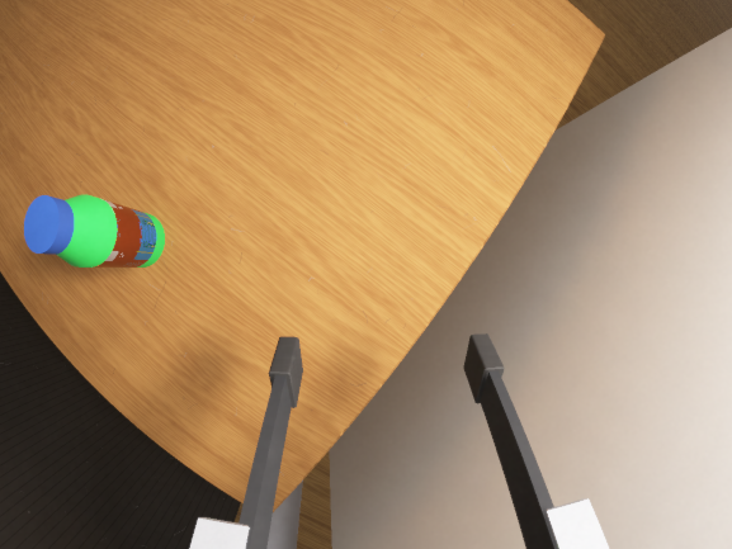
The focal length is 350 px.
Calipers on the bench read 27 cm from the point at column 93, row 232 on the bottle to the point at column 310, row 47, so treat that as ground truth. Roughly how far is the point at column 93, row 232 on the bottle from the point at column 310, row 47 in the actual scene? 27 cm
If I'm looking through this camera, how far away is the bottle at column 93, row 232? 18.7 cm
